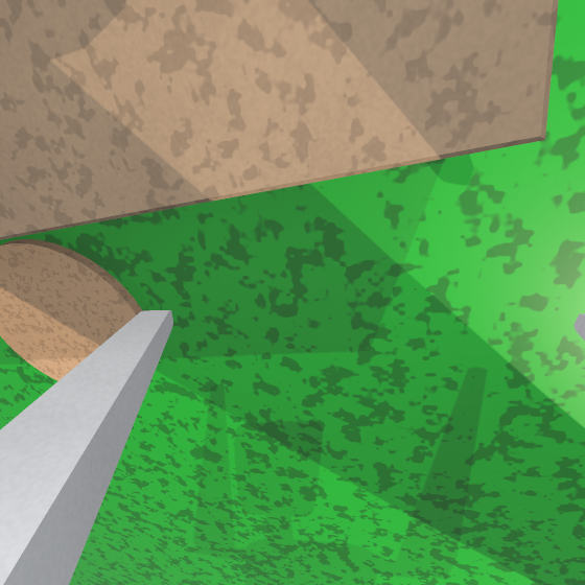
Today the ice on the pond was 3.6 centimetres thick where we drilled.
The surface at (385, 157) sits 5.2 centimetres from the camera.
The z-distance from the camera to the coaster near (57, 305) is 16.2 centimetres.
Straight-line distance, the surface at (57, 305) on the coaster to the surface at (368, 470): 16.4 centimetres.
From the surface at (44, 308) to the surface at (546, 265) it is 19.4 centimetres.
